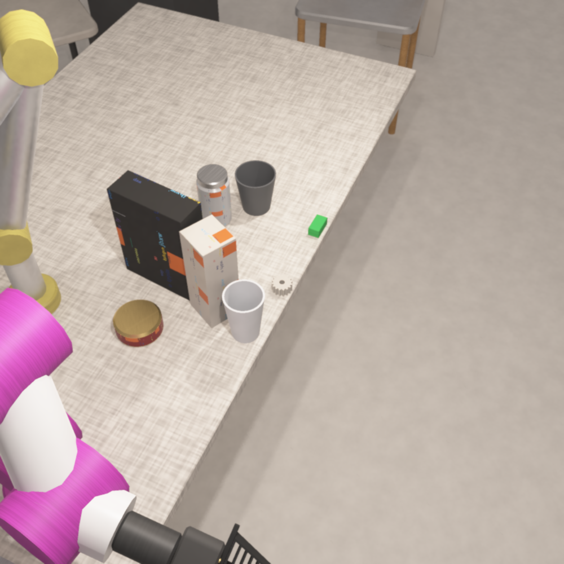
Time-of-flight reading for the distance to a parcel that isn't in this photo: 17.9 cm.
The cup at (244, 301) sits 122.3 cm from the camera.
